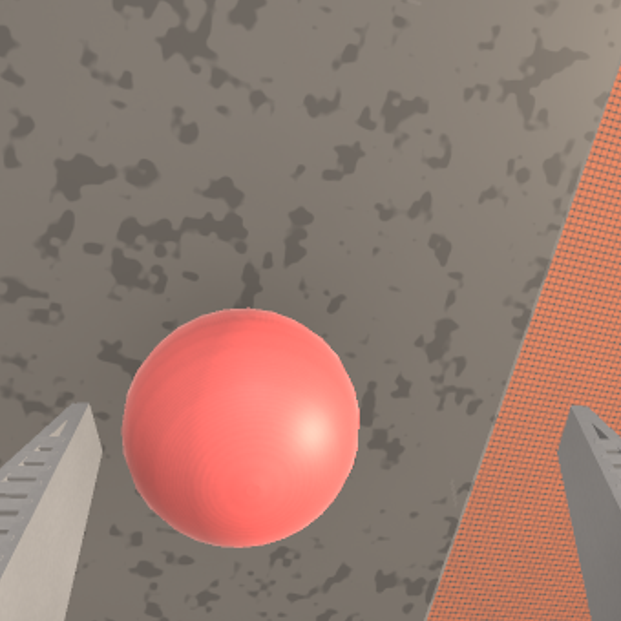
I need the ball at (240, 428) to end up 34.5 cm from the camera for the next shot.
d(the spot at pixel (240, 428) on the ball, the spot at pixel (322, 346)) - 2.5 cm
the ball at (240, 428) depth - 12.4 cm
